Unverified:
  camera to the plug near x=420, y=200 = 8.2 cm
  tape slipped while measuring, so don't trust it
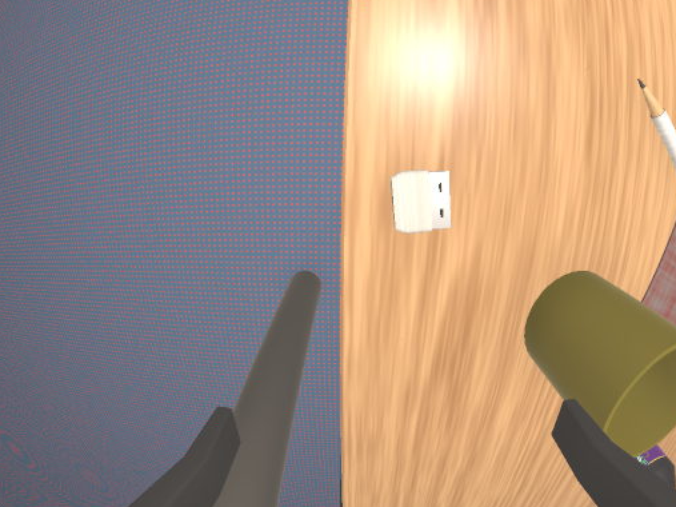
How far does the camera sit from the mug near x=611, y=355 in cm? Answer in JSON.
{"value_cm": 12.8}
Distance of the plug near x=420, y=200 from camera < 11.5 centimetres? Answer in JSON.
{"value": false}
